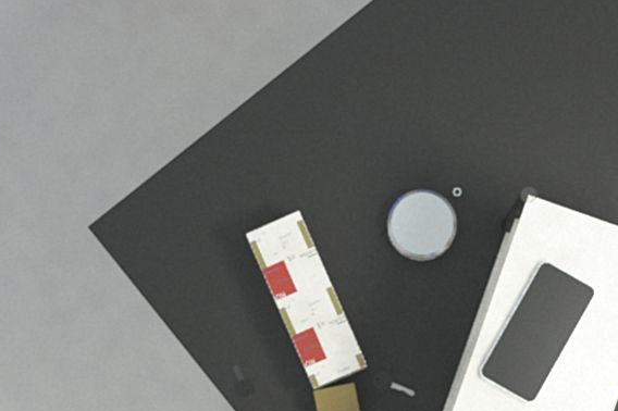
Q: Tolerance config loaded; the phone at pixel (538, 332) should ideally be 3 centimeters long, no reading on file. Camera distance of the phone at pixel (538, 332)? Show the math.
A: Actual span: about 14.7 cm
Edges: (504, 391), (571, 273)
Span in pixels = sqrt((571 - 504)^2 + (391 - 273)^2) = 136 px
Focal length: about 1930 px
Depth = focal length * actual span / span in pixels = 1930 * 14.7 / 136 = 208.6 cm
